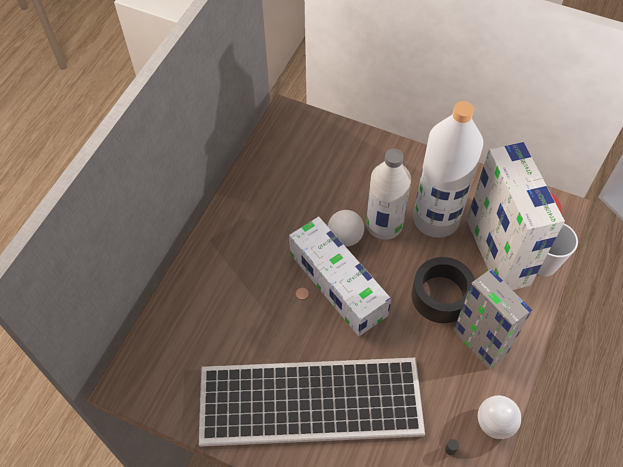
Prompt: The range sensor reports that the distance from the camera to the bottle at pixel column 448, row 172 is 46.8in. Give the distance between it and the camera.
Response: 46.8in

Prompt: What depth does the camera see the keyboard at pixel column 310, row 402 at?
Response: 46.7in

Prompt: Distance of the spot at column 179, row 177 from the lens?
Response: 50.8in

